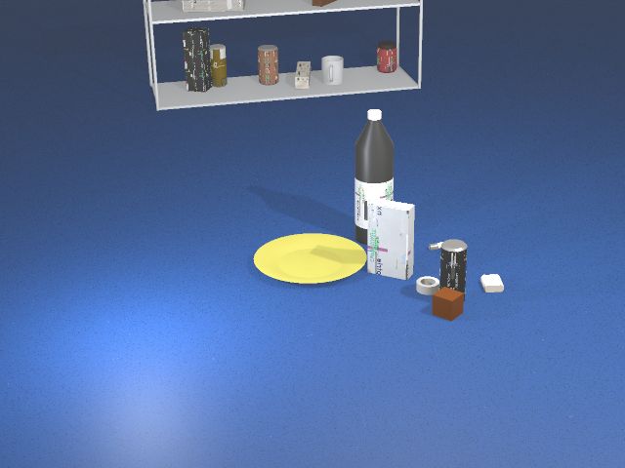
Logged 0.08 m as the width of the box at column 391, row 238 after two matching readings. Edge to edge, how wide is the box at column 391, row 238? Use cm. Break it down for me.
True span = 8.0 cm (given)
So the width is 8.0 cm.
